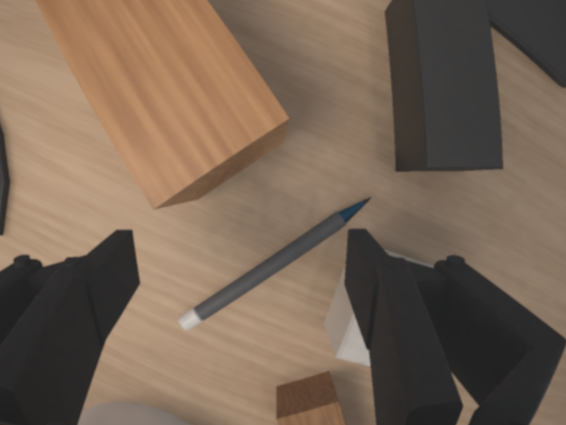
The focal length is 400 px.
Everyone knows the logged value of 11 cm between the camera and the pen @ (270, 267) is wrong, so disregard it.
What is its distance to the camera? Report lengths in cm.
18.2
